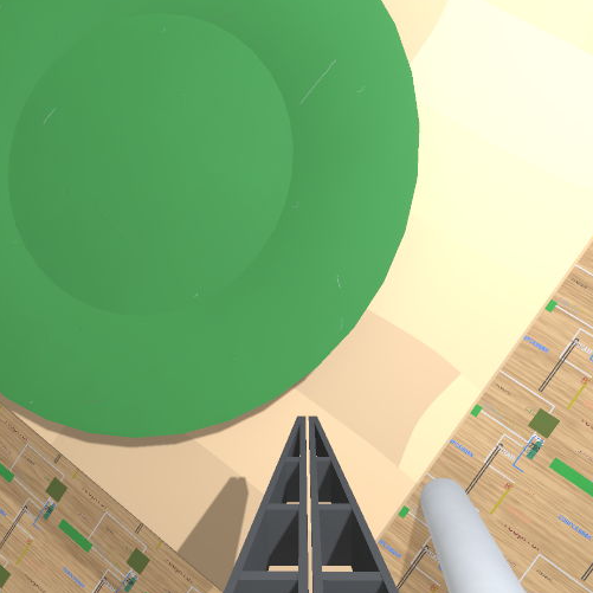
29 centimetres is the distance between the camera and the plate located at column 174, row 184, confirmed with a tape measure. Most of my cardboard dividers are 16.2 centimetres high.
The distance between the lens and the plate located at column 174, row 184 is 29 centimetres.
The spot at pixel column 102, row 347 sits 28.5 centimetres from the camera.
